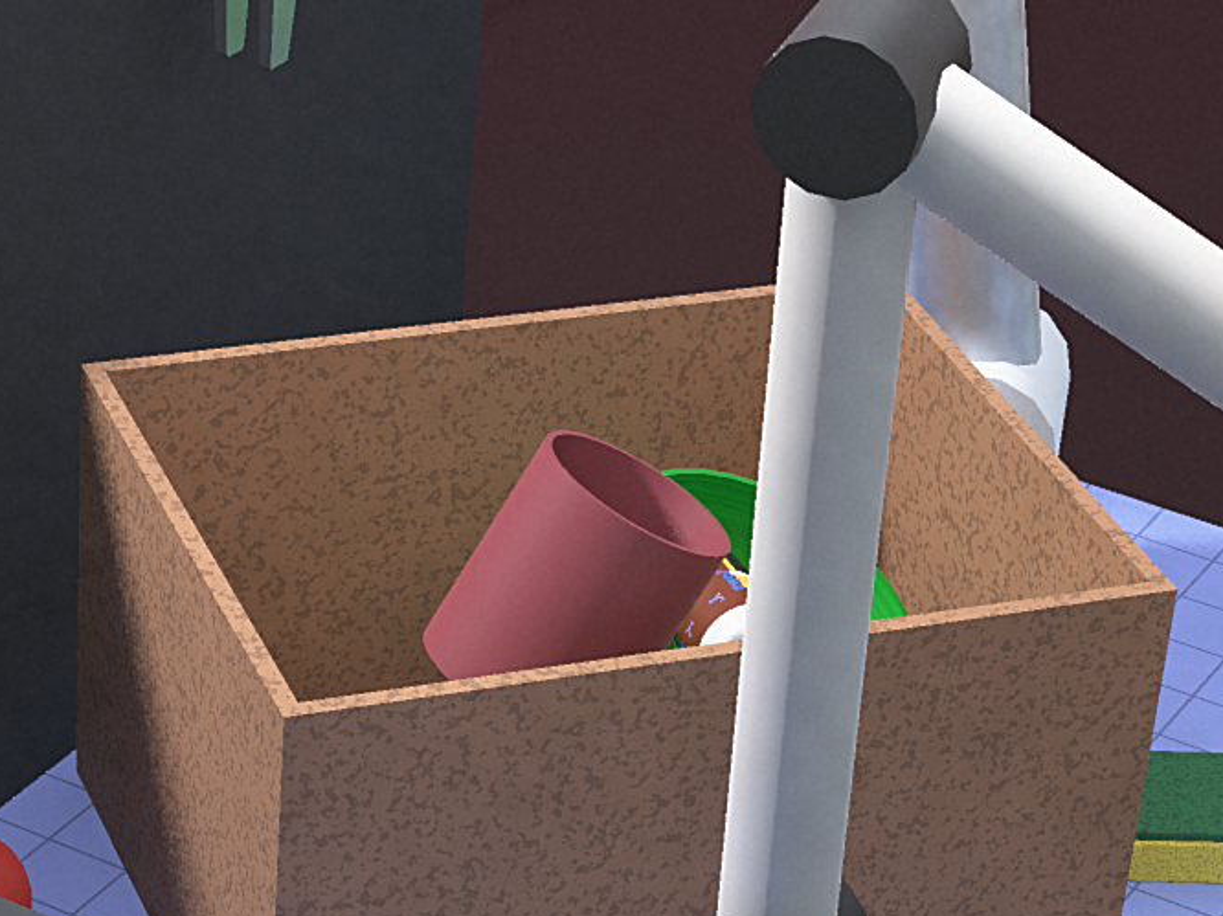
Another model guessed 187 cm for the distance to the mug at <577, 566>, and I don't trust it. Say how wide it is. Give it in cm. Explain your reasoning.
Depth ≈ 186.2 cm
Edge pixels: (487, 533), (666, 645)
Size in the image = √((666 - 487)² + (645 - 533)²) = 211 px
Focal length ≈ 4440 px
Real size = depth · size in the image / focal length = 186.2 · 211 / 4440 = 8.8 cm
